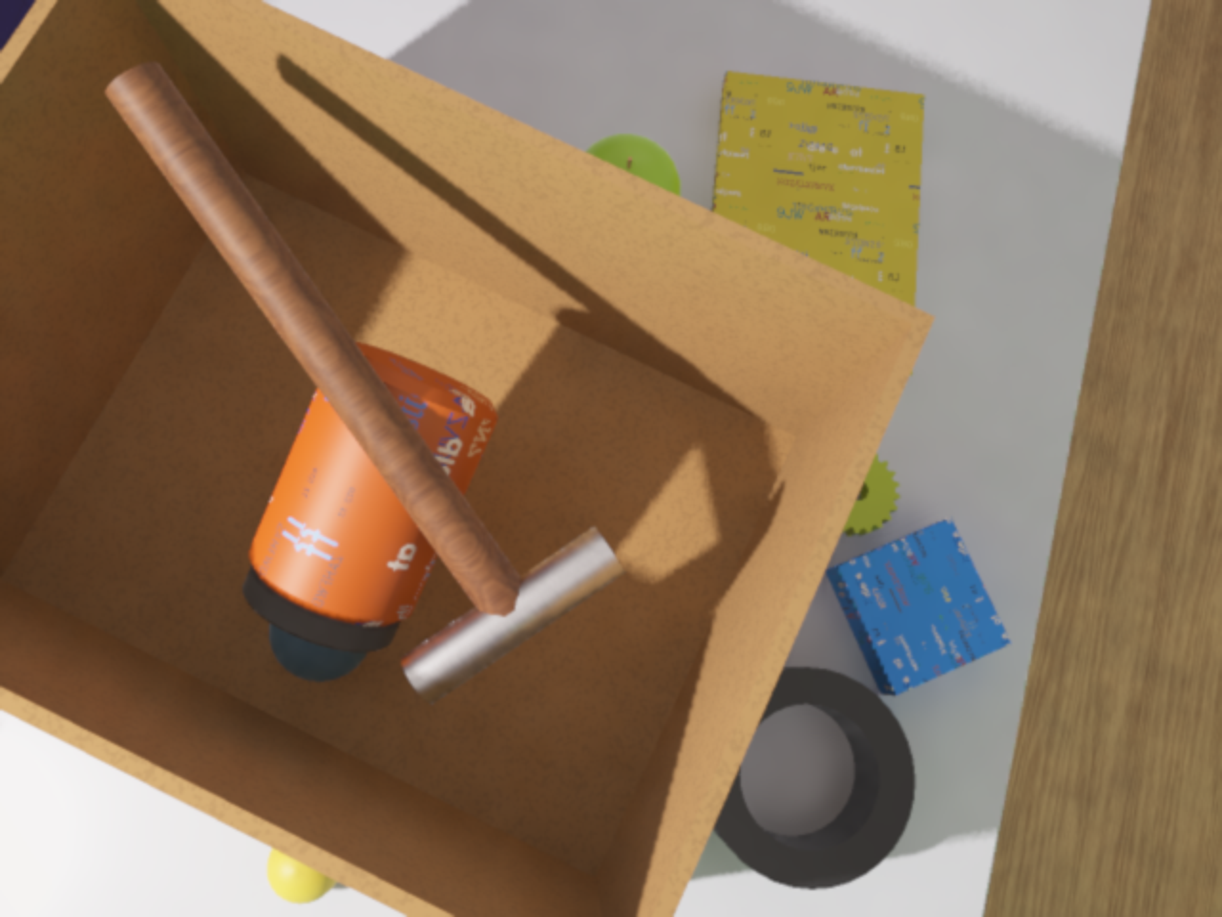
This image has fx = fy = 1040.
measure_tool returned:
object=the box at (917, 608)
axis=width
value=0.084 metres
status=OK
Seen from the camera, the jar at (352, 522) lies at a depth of 0.501 metres.
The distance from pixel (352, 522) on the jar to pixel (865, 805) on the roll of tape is 0.336 metres.
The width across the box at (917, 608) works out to 0.084 metres.
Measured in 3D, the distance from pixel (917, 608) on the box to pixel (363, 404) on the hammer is 0.356 metres.
